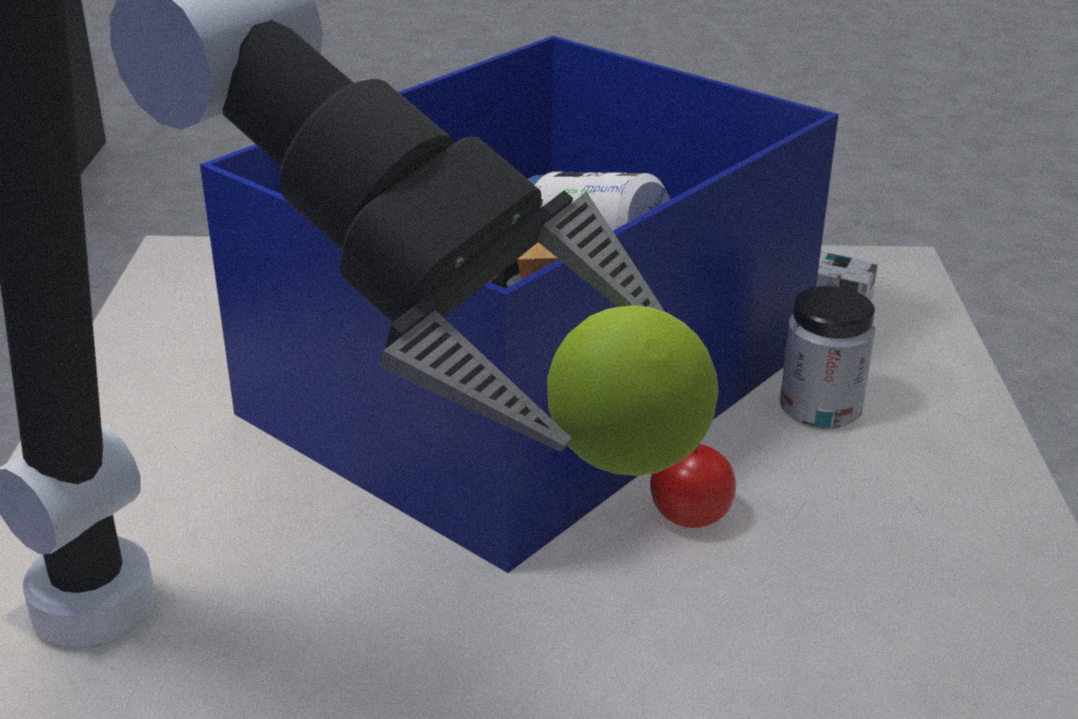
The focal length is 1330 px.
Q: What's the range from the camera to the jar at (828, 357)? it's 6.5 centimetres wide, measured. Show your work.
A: Actual size ≈ 6.5 cm (given)
Opposite edges: (786, 352), (869, 362)
Apparent size = √((869 - 786)² + (362 - 352)²) = 84 px
Depth = focal length · actual size / apparent size = 1330 · 6.5 / 84 = 102.9 cm
